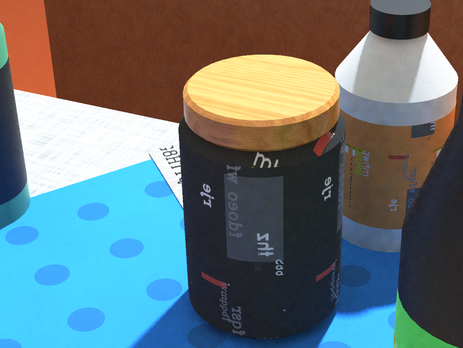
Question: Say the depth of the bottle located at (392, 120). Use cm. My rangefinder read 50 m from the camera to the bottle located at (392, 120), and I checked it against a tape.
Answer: I think there's been a mix-up: it looks like 49.9 cm, not 50 m.

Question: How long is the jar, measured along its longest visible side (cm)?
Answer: 13.4 cm

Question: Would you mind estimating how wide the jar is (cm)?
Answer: 7.3 cm

